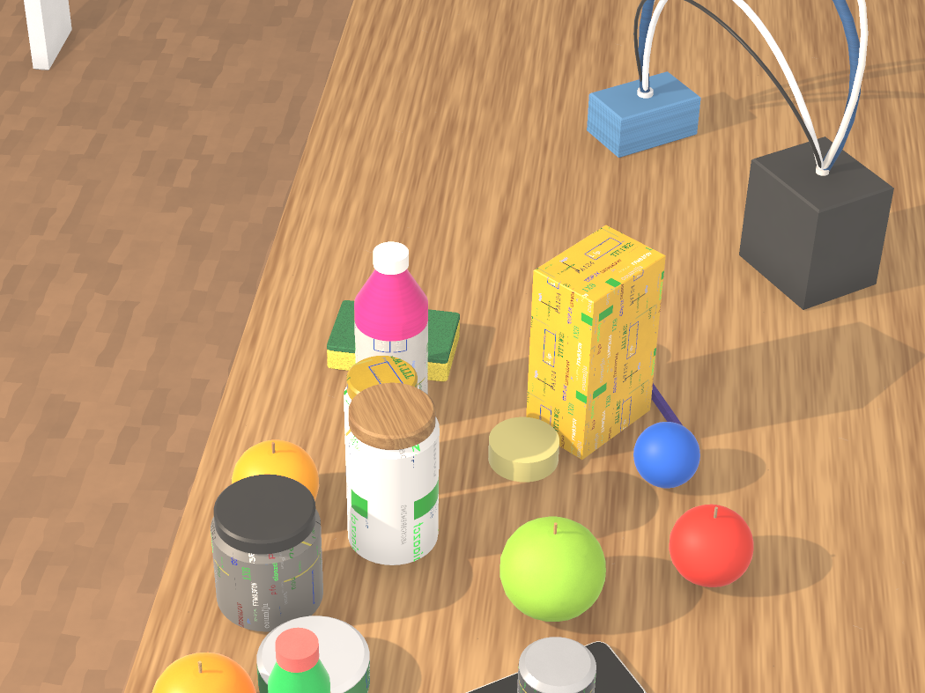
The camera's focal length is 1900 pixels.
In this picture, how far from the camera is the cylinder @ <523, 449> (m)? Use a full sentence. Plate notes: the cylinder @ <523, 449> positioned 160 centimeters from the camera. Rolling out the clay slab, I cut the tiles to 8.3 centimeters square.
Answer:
The distance between the lens and the cylinder @ <523, 449> is 1.6 m.
